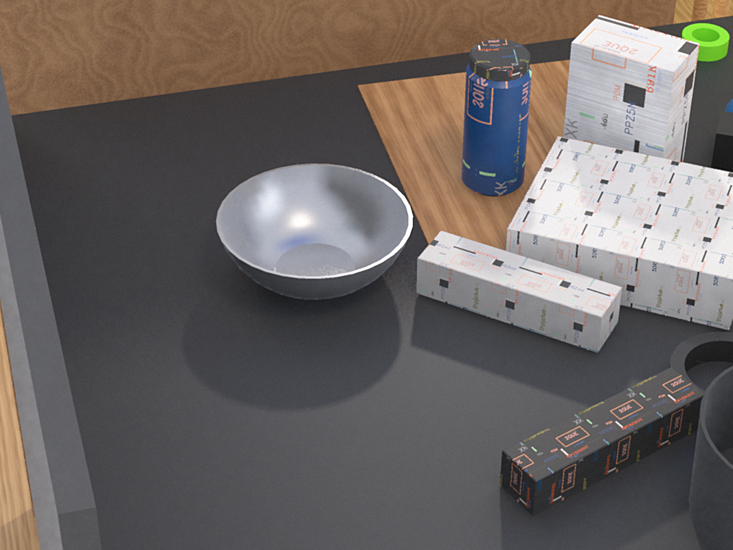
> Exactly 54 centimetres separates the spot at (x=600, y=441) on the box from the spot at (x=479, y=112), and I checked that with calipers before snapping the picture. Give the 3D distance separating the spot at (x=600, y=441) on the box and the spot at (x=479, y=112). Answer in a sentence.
No need to estimate: it's 54 centimetres.
